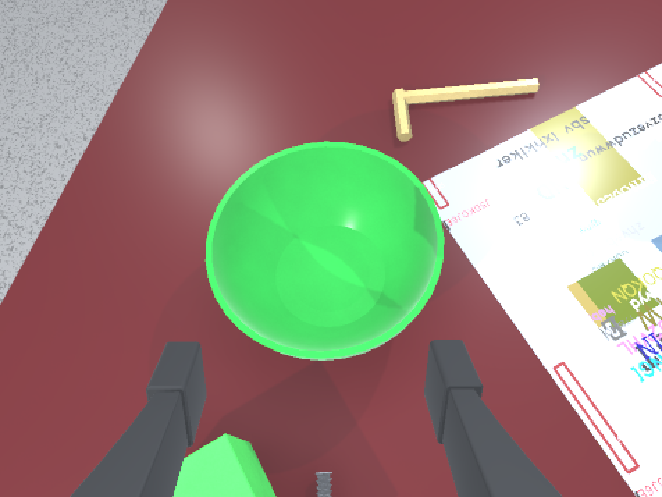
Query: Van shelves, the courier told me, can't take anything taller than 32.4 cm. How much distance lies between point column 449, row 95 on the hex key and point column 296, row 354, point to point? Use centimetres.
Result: 19.1 cm
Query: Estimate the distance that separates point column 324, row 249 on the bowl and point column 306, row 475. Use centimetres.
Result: 11.3 cm
